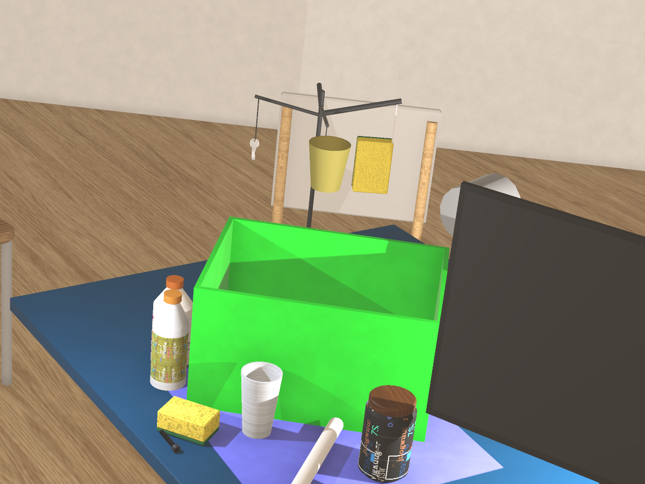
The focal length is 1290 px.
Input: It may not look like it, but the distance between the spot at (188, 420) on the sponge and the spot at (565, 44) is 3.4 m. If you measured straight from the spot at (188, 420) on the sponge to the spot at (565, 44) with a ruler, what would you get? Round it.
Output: 3.4 m
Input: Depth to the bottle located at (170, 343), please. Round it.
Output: 1.9 m
